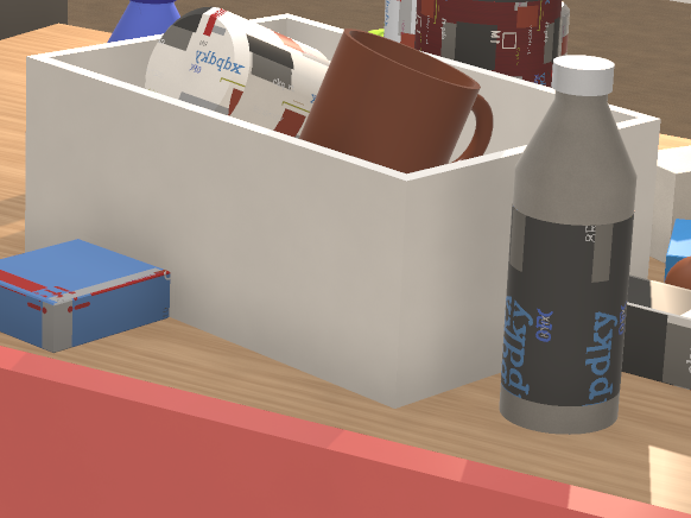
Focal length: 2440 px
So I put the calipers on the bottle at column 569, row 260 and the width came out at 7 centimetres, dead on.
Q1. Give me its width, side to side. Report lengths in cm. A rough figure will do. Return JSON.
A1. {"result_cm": 7}

